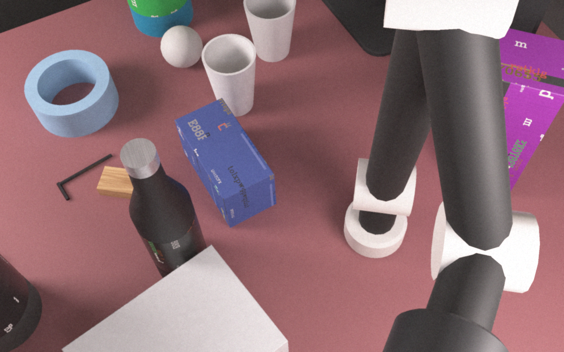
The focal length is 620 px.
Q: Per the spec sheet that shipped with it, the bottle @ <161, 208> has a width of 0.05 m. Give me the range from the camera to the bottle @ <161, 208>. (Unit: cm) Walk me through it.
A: True size = 5.0 cm (from the question)
Endpoints: (130, 217), (186, 188)
Size in the image = sqrt((186 - 130)^2 + (217 - 188)^2) = 63 px
Distance = focal length * true size / size in the image = 620 * 5.0 / 63 = 49.2 cm
